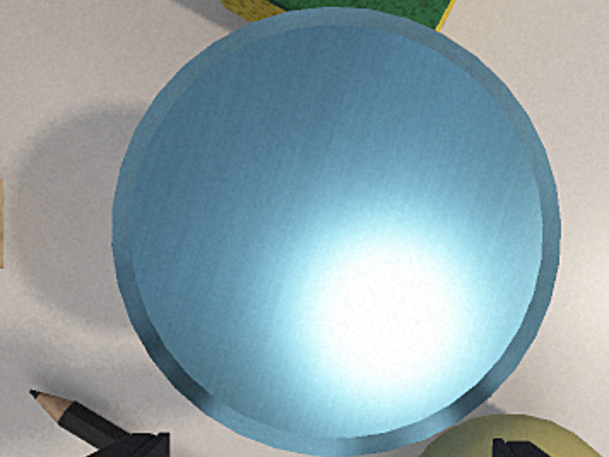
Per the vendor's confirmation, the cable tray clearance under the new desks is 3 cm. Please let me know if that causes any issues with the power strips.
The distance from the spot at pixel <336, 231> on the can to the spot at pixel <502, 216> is 2.4 cm.
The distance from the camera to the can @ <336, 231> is 9 cm.
